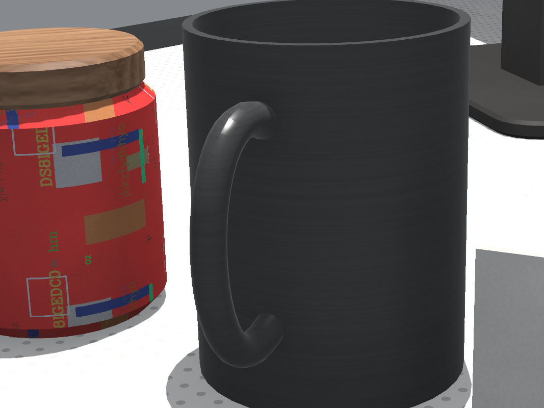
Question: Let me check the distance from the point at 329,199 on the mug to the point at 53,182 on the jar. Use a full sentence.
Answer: The distance from the point at 329,199 on the mug to the point at 53,182 on the jar is 107mm.

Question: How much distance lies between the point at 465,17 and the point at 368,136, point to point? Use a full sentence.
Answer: Between the point at 465,17 and the point at 368,136, the distance is 55mm.

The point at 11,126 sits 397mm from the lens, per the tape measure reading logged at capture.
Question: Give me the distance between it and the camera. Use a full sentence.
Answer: The range from the camera to the point at 11,126 is 397mm.

